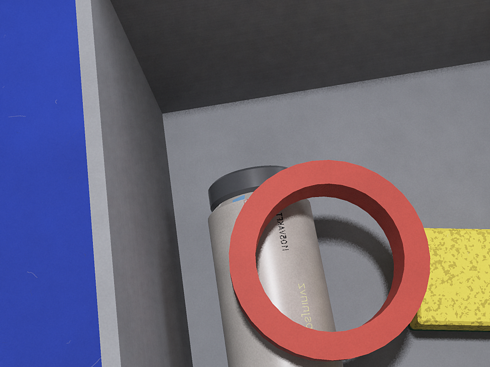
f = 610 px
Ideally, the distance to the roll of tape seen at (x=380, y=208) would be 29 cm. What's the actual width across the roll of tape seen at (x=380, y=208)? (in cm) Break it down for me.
Distance ≈ 30.7 cm
Edge pixels: (232, 283), (426, 237)
Span in the image = √((426 - 232)² + (283 - 237)²) = 199 px
Physical span = distance × span in the image / focal length = 30.7 × 199 / 610 = 10.0 cm
